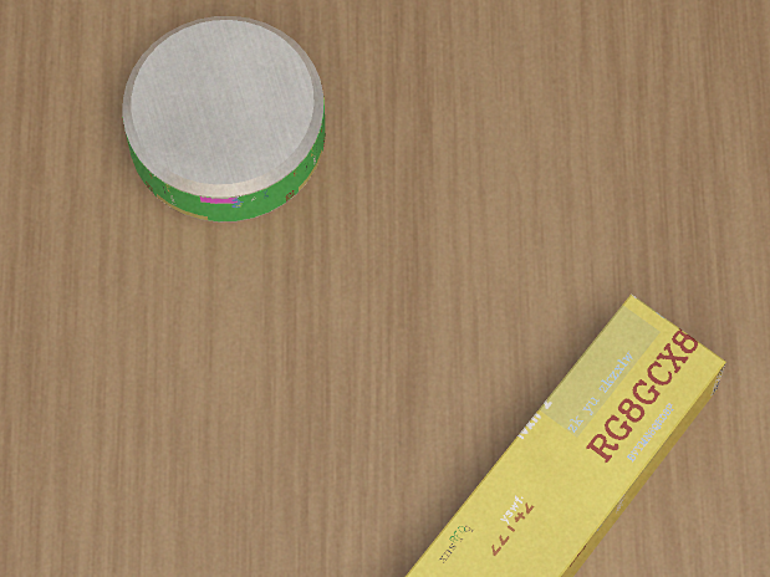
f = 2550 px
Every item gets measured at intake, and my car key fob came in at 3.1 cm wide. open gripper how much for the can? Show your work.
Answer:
Depth ~ 107.1 cm
Opposite edges: (123, 119), (325, 119)
Size in the image = 325 - 123 = 202 px
Real size = depth * size in the image / focal length = 107.1 * 202 / 2550 = 8.5 cm
